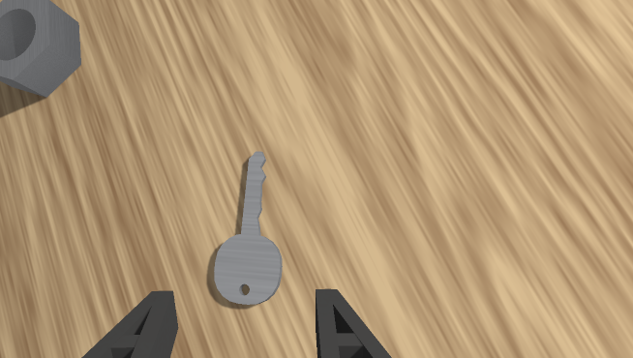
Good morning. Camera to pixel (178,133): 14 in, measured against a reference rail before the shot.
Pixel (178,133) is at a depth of 14 in.
